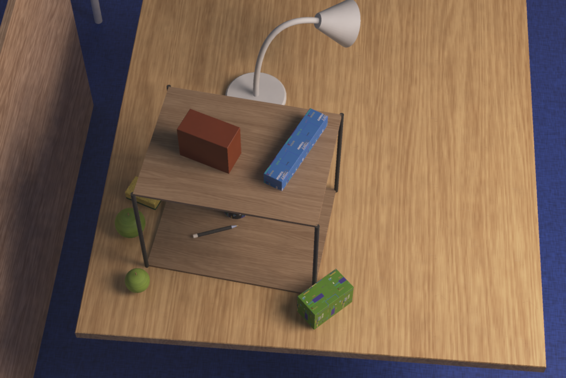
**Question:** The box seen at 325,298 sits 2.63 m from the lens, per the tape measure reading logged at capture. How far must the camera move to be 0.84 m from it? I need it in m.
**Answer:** 1.79

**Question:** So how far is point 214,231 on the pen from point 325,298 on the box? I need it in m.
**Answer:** 0.36

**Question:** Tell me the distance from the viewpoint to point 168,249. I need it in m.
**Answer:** 2.78

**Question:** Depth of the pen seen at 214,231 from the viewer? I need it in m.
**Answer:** 2.8

